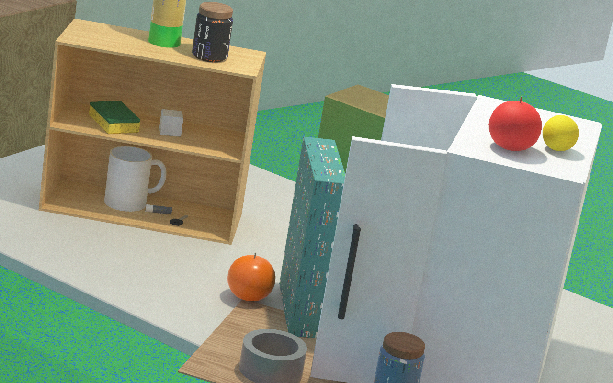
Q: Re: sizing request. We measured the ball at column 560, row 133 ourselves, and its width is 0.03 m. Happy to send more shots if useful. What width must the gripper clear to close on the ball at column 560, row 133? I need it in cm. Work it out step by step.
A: Actual size = 3.0 cm (your figure)
Answer: 3.0 cm
